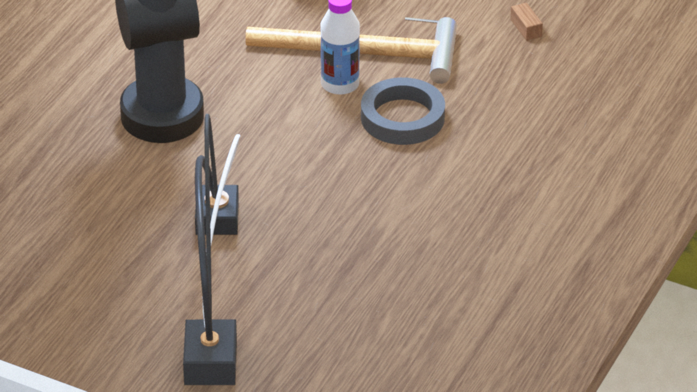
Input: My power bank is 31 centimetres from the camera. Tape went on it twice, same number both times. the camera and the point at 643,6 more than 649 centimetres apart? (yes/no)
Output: No
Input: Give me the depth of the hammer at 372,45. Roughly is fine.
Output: The hammer at 372,45 sits 389 centimetres from the camera.
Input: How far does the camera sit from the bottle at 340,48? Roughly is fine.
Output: The bottle at 340,48 is at a depth of 379 centimetres.
